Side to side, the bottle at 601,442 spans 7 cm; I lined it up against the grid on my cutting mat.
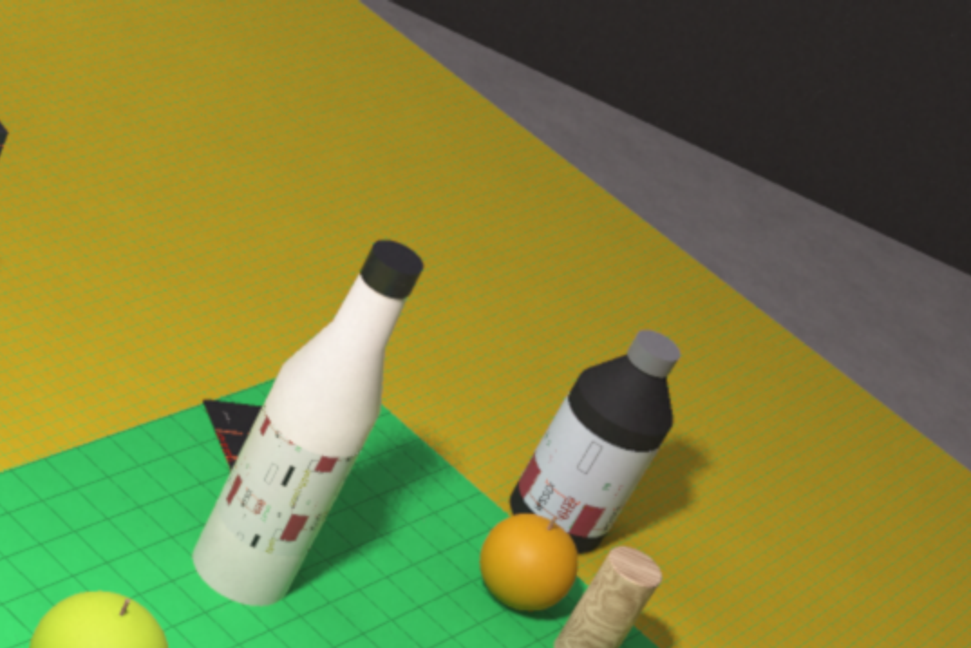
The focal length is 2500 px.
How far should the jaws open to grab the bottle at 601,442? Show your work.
Physical span ≈ 7.0 cm (your figure)
Answer: 7.0 cm
